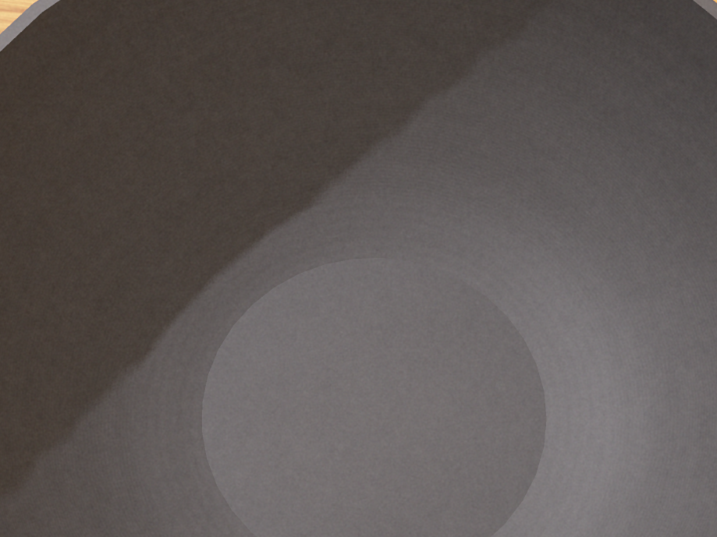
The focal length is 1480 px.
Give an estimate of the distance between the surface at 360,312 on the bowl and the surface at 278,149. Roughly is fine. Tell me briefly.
Estimated: 4 cm.
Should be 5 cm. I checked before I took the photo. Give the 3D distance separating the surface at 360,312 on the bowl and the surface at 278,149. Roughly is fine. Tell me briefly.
5 cm
